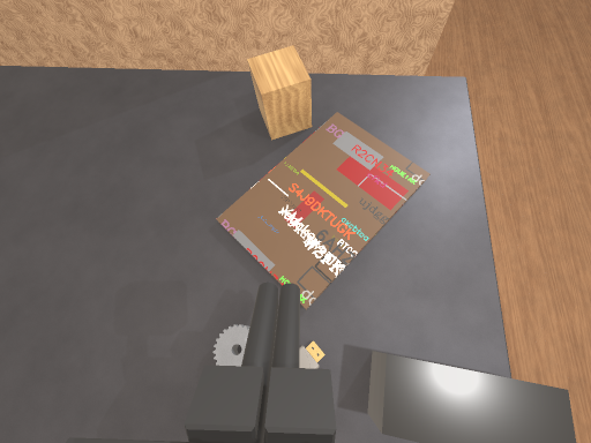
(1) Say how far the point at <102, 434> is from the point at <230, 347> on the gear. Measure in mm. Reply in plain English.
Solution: About 122 mm.
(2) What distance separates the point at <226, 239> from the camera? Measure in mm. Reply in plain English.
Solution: It's 281 mm away.
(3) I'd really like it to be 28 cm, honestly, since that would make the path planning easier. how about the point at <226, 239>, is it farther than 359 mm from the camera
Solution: Nope.
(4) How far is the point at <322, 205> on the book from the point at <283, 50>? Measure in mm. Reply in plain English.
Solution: 162 mm or so.
